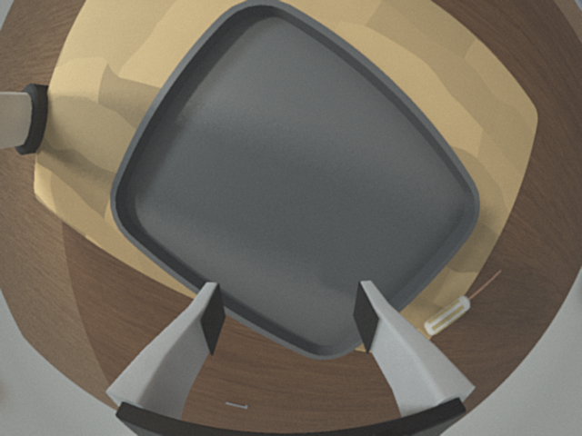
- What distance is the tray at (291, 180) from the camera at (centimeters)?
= 15.6
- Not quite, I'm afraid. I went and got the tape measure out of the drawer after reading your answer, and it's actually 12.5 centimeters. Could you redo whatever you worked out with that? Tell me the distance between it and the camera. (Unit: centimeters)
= 12.5
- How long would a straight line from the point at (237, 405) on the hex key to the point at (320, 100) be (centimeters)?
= 31.8
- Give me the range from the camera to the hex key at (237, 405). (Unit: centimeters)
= 20.4
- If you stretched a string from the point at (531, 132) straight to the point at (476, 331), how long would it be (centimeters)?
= 22
